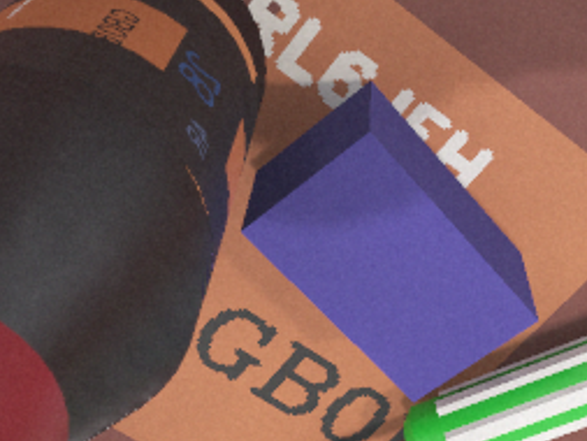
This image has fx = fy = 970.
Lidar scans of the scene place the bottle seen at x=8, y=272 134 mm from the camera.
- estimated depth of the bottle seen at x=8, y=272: 134 mm
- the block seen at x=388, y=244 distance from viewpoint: 242 mm
